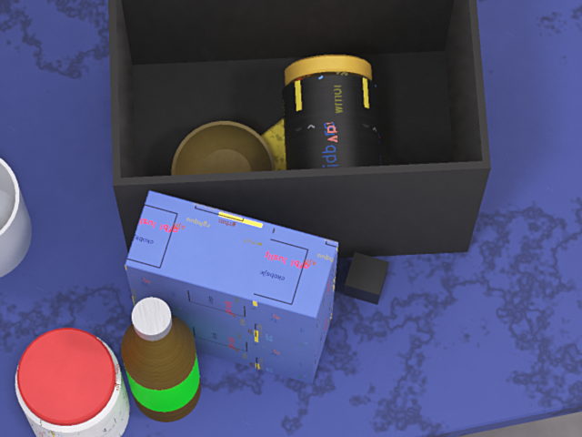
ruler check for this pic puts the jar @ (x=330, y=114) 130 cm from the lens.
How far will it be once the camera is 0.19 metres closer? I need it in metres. That comes to 1.11 metres.
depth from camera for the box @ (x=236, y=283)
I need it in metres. 1.19 metres.
